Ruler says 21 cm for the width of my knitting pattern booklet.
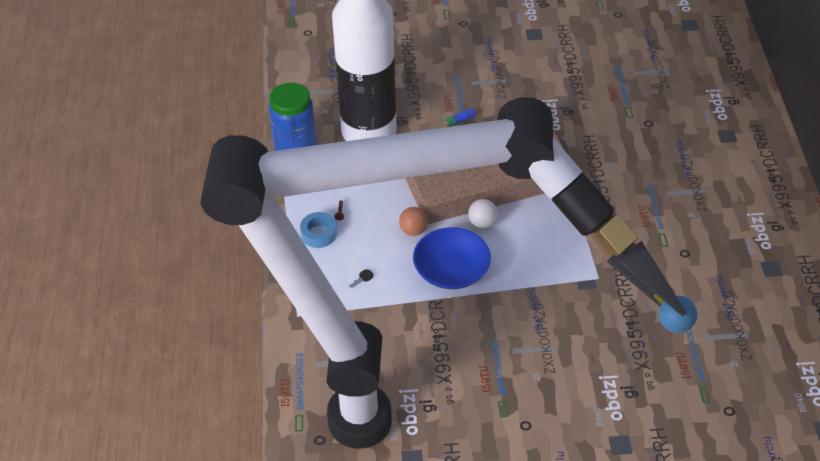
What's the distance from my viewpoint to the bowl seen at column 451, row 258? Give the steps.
True size: about 11.1 cm
Opposite edges: (412, 258), (490, 258)
Apparent size = 490 - 412 = 78 px
Focal length: about 1240 px
Depth = focal length * true size / apparent size = 1240 * 11.1 / 78 = 176.5 cm
